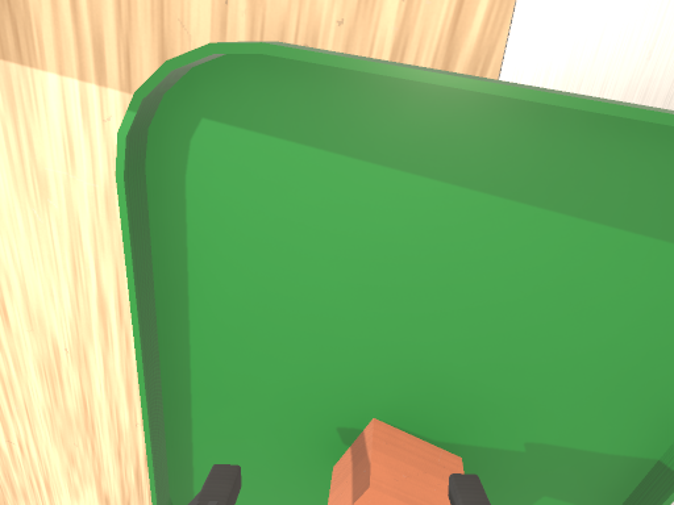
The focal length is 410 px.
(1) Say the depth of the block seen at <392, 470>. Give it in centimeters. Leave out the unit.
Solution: 14.6
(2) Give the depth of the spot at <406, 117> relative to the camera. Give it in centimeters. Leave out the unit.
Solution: 10.8
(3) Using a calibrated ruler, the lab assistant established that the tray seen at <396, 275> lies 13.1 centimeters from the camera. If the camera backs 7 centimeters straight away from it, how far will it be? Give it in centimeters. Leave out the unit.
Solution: 20.1
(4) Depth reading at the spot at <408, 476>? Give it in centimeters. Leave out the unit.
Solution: 14.7
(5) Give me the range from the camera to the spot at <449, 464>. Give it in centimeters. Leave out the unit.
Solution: 16
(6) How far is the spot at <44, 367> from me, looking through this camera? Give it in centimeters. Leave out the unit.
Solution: 18
